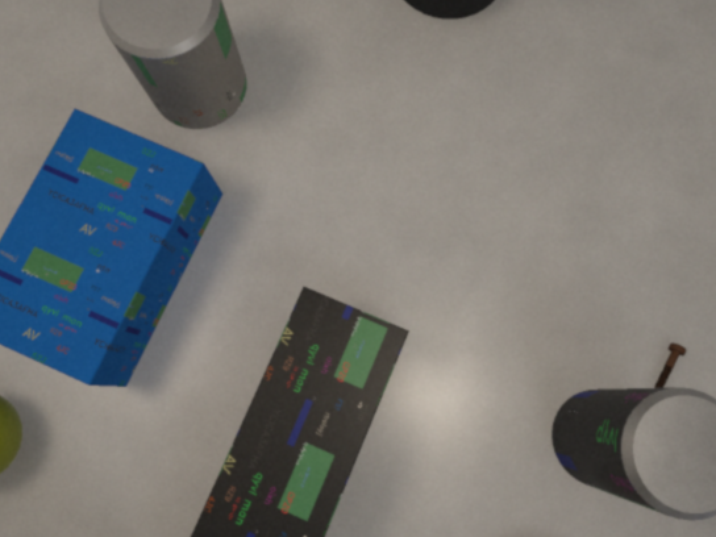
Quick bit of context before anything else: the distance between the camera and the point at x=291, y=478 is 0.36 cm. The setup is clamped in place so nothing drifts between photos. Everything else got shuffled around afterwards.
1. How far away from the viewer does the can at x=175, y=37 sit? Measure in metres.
0.372 m
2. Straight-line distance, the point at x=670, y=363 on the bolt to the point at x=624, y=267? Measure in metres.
0.075 m
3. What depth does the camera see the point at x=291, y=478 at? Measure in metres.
About 0.36 m, going by the photo. Is 0.36 cm a typo?
